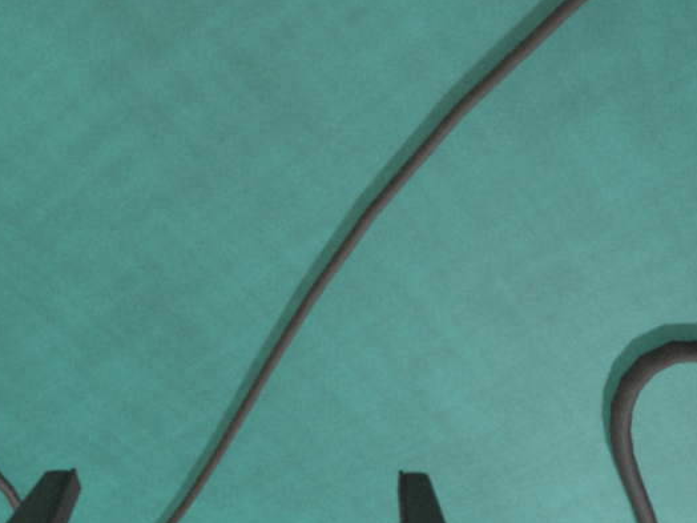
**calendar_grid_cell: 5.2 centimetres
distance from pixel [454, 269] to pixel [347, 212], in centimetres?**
3.6 centimetres

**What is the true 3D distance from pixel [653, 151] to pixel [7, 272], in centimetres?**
17.5 centimetres

